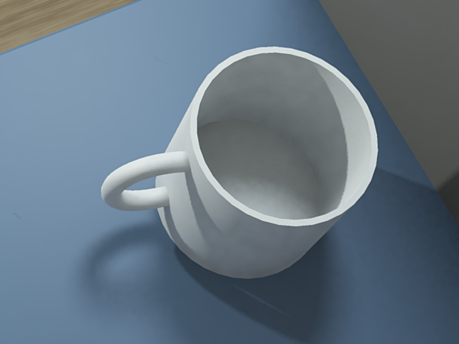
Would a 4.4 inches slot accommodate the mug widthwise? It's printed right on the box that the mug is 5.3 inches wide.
no
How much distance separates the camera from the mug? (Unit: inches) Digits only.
29.2
